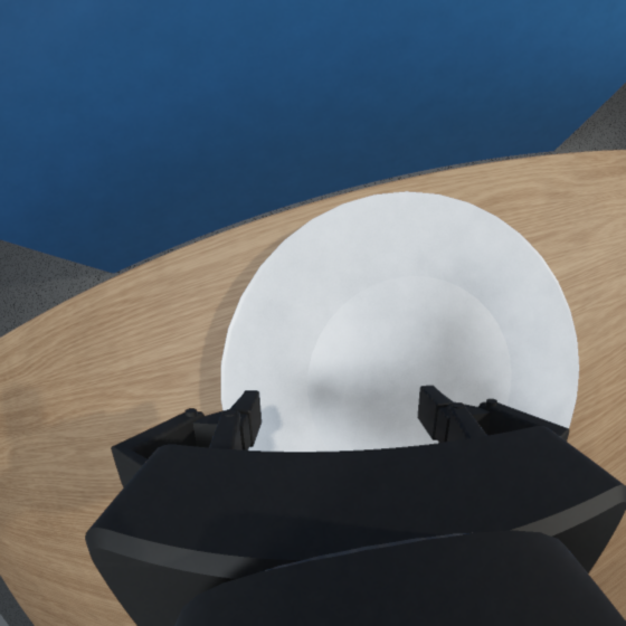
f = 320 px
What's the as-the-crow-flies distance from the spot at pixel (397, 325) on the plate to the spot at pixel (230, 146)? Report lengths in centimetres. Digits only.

60.6

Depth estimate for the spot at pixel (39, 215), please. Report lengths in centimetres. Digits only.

54.2

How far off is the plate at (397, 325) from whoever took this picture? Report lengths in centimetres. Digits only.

21.5

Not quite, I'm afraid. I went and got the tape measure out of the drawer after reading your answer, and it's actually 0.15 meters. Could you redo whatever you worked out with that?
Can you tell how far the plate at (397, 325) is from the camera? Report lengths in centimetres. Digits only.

15

